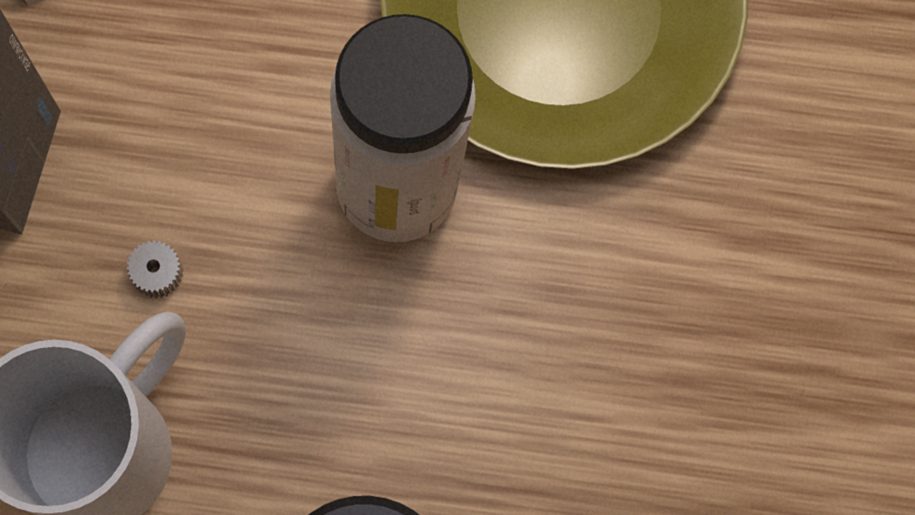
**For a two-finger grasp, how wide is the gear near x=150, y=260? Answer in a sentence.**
For the gear near x=150, y=260, the width is 0.026 m.

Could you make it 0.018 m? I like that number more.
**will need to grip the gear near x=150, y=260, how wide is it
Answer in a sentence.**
Measured across, the gear near x=150, y=260 comes to 0.026 m.

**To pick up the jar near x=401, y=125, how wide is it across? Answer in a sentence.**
In reality, the jar near x=401, y=125 is 0.057 m wide.

